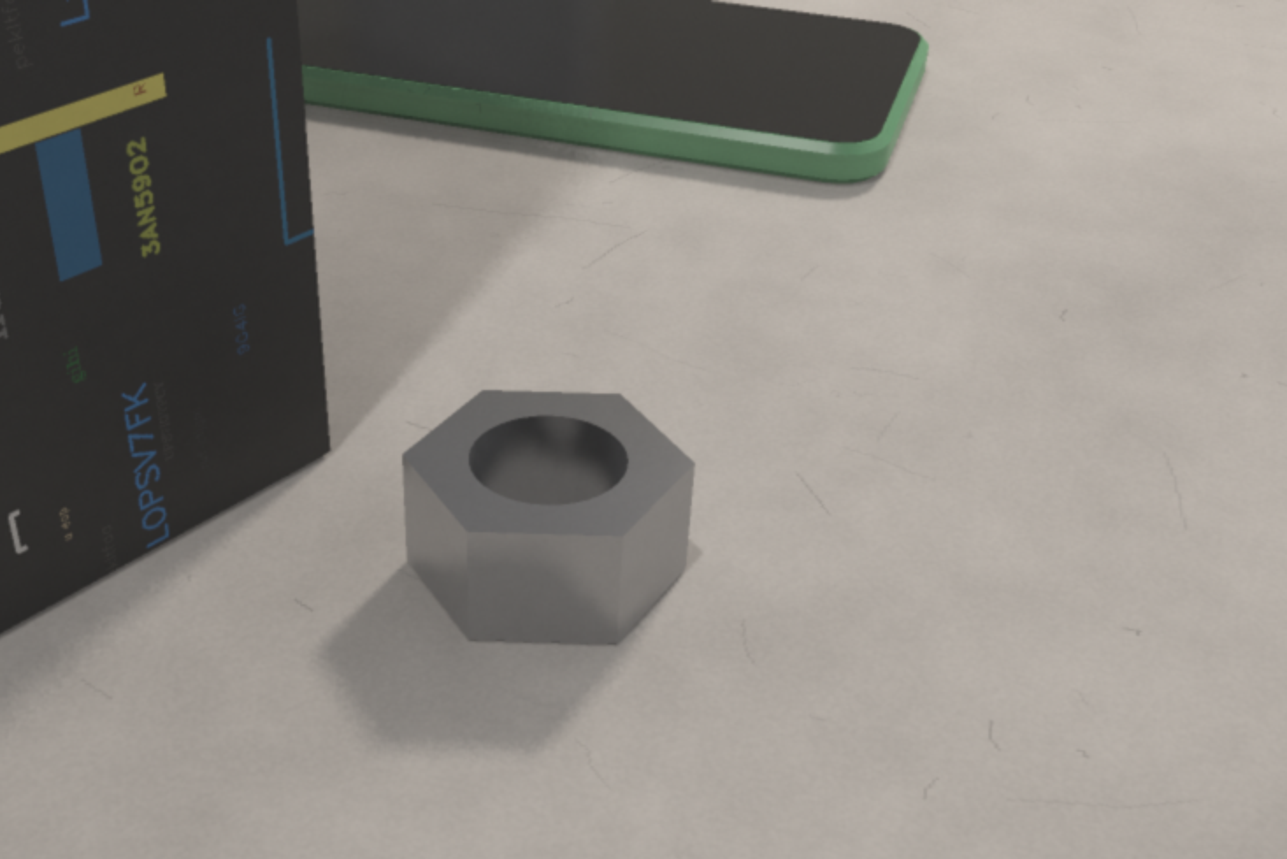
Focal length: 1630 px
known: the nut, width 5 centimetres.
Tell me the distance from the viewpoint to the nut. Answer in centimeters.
26.8
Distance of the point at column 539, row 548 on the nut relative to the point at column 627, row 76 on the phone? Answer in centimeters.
23.5
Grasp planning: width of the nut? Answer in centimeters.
5
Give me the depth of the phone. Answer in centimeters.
45.9
